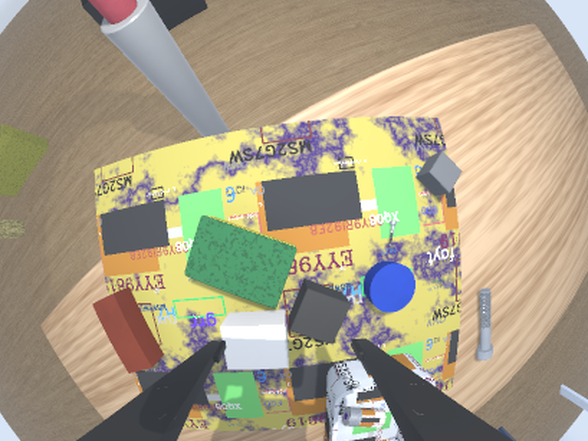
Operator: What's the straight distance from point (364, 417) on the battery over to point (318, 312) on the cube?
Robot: around 0.165 m
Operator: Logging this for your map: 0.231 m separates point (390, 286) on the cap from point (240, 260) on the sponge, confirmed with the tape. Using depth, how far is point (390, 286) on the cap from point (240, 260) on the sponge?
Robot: 0.231 m
